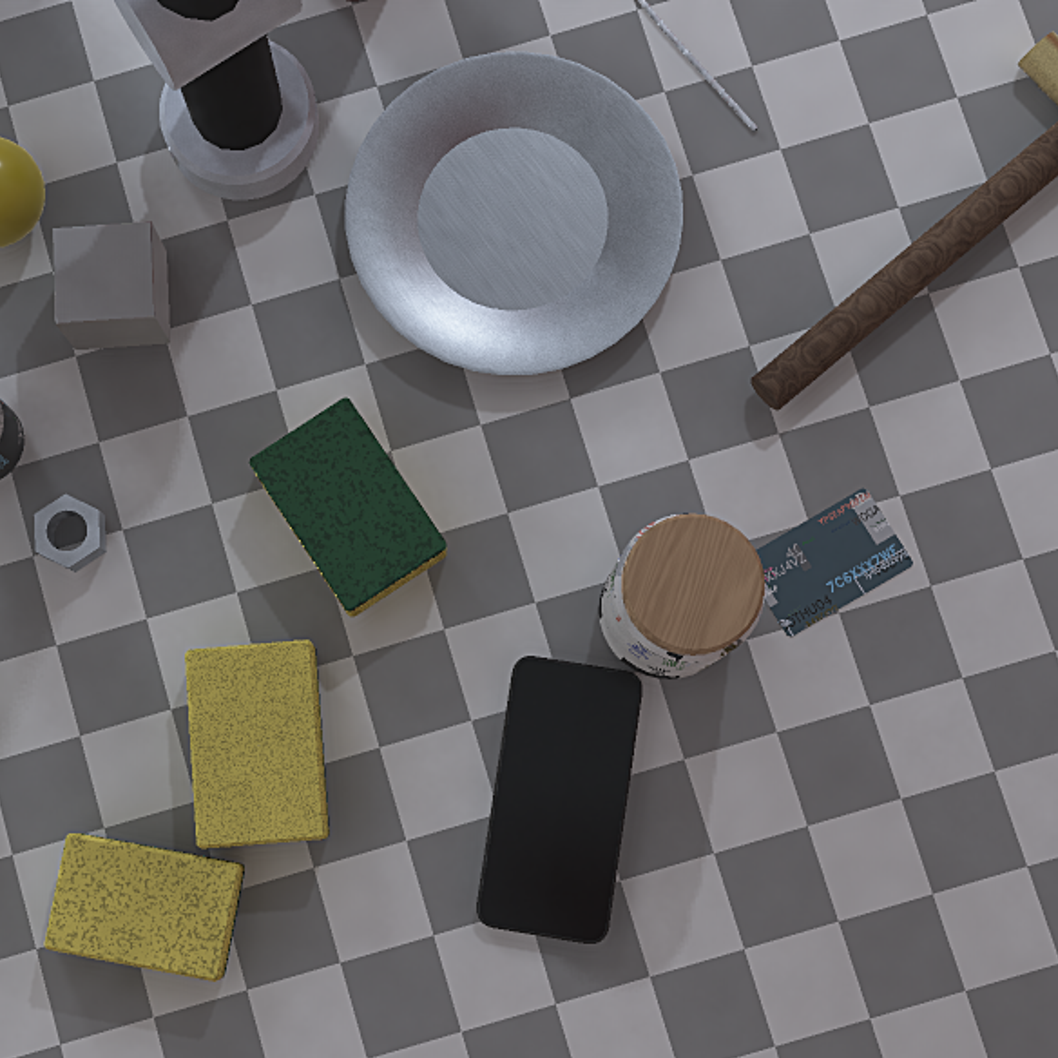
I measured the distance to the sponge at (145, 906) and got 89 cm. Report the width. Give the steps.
Distance from the camera ≈ 89.0 cm, as given
Endpoints: (133, 964), (156, 848)
Size in the image = √((156 - 133)² + (964 - 848)²) = 118 px
Focal length ≈ 1830 px
Physical size = distance from the camera · size in the image / focal length = 89.0 · 118 / 1830 = 5.7 cm
